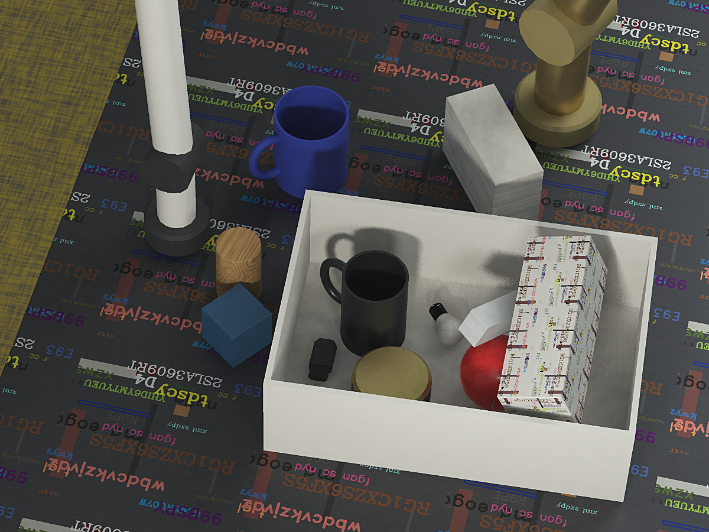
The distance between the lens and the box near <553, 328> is 9.3 ft.
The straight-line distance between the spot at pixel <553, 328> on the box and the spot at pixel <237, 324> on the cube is 1.1 ft.
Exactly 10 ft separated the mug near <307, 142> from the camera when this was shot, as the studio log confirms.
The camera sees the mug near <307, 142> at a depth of 10 ft.
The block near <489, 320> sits 9.4 ft from the camera.
